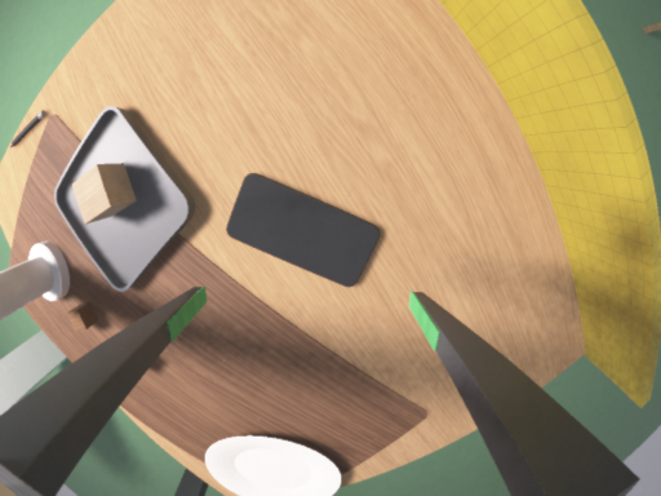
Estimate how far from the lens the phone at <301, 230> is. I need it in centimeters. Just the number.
29.9
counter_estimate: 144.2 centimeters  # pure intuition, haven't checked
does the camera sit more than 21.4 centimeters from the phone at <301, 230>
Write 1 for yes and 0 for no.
1
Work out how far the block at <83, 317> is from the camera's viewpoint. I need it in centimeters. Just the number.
31.1
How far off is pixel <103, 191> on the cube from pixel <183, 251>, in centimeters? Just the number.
11.3
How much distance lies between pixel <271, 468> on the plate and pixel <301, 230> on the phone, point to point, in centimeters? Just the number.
40.2
